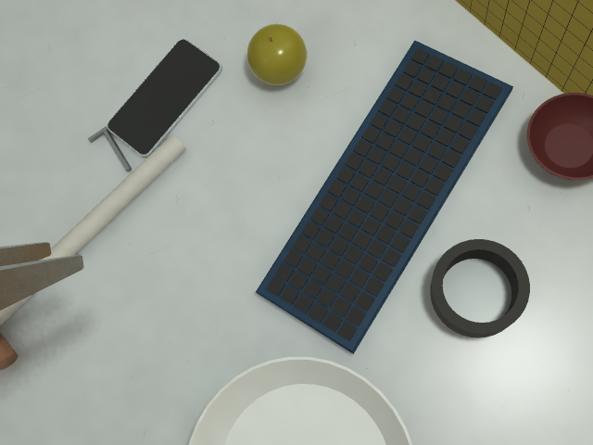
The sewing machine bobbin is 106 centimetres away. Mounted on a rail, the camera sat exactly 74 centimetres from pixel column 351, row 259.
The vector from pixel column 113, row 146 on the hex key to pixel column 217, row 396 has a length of 34 centimetres.
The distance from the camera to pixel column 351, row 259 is 74 centimetres.
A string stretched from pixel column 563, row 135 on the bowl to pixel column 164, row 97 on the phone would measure 47 centimetres.
